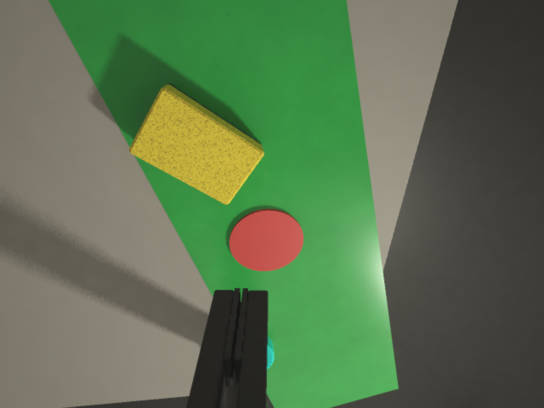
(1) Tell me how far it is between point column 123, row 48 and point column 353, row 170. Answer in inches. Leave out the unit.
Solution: 9.7
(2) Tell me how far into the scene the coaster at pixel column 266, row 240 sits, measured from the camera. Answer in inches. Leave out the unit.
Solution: 14.3
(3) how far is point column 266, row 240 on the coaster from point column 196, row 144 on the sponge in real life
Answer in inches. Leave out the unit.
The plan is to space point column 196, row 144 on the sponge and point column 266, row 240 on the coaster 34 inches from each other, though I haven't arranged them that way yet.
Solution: 5.7
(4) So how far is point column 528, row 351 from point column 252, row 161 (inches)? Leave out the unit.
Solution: 105.2
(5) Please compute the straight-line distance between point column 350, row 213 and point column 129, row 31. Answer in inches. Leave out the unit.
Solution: 11.2
